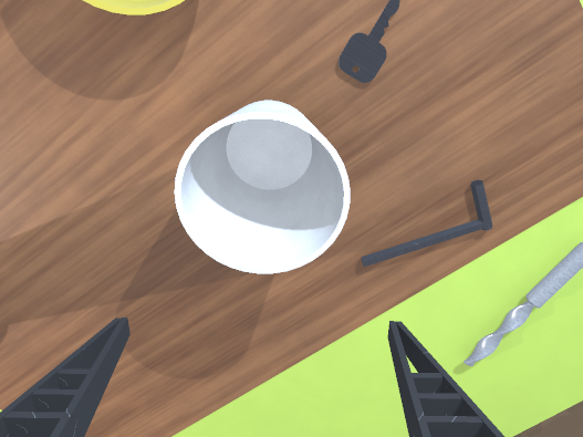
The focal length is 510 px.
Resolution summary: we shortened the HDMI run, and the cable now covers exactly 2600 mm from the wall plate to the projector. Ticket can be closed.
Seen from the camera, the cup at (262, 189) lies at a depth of 317 mm.
